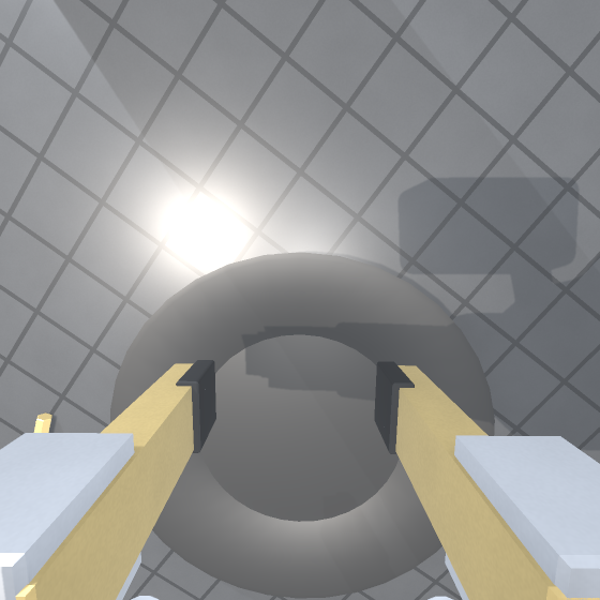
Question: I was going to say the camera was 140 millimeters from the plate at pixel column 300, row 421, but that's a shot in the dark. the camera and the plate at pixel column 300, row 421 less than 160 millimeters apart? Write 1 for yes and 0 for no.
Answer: 0

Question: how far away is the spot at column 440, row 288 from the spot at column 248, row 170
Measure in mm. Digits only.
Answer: 118

